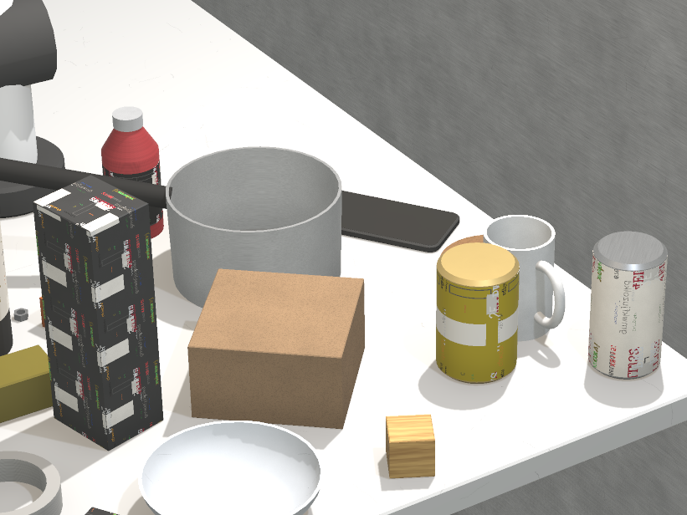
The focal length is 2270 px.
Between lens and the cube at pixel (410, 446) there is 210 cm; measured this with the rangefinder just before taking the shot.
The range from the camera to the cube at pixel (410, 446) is 210 cm.
